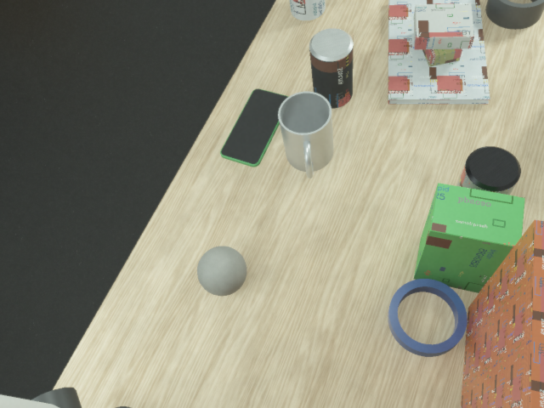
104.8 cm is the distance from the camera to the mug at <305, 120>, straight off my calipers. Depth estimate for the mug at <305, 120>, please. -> 104.8 cm
